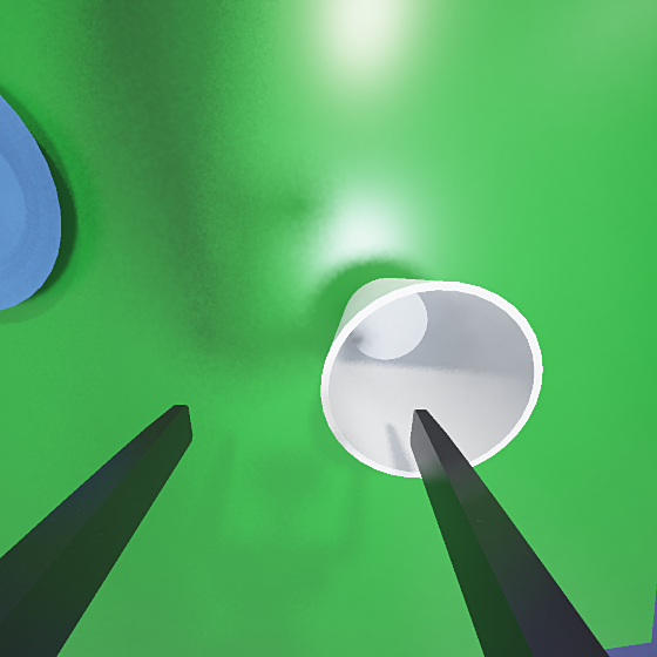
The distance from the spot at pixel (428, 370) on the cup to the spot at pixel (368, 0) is 20.4 cm.
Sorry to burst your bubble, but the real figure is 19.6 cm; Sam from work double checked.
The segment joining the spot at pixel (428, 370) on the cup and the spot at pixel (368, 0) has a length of 19.6 cm.
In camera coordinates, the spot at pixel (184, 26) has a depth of 15.4 cm.
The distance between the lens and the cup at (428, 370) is 18 cm.
